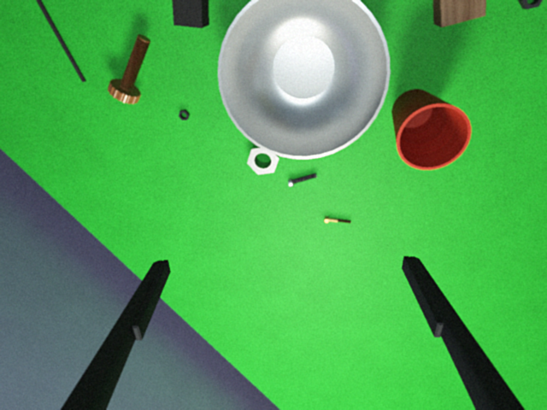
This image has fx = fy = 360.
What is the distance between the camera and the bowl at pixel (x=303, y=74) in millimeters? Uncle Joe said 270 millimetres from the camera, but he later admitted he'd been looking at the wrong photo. 437 millimetres
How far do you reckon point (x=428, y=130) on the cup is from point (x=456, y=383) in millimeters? 590 millimetres
